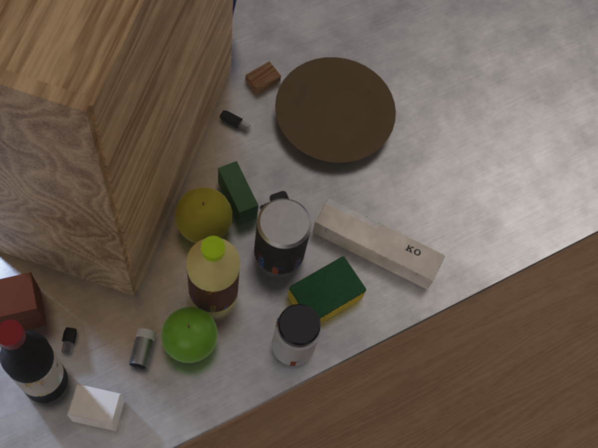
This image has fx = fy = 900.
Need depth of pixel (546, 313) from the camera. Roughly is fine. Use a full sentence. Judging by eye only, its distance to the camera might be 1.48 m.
The camera is separated from pixel (546, 313) by 1.98 m.

